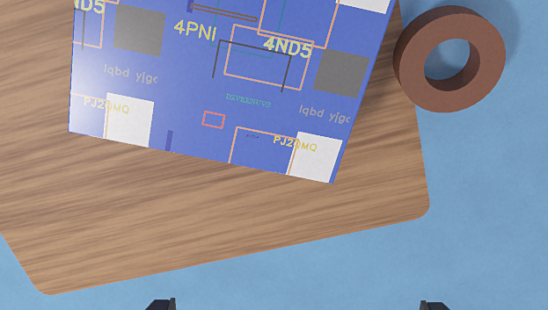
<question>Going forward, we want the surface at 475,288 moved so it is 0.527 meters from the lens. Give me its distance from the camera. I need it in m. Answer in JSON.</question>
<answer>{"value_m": 0.433}</answer>
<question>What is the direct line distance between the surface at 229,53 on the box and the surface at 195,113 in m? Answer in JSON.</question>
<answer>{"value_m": 0.039}</answer>
